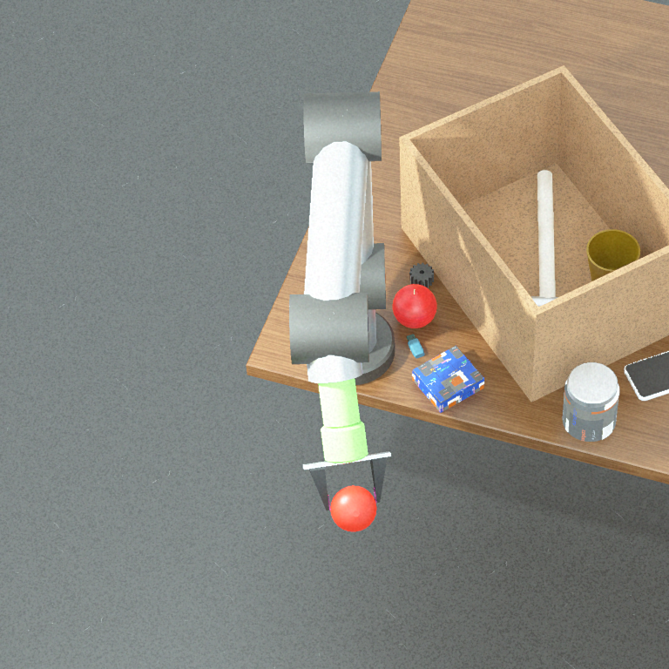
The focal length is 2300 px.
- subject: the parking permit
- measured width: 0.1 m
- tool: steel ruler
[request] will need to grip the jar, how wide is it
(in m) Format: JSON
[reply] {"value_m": 0.08}
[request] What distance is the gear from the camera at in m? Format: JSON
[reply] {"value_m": 3.64}
